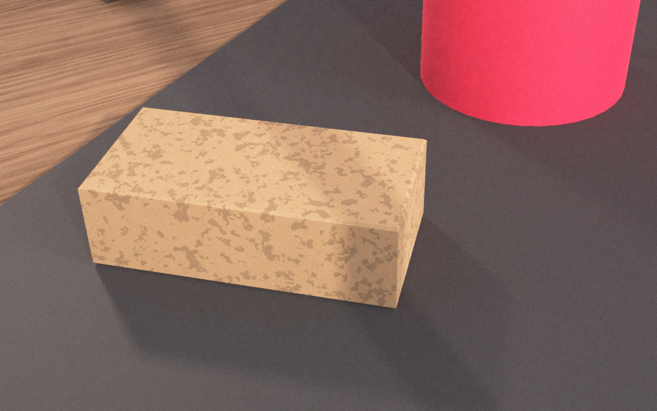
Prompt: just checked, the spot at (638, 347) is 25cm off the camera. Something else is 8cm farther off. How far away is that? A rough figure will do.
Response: Going by the figure you gave, it's 33cm.

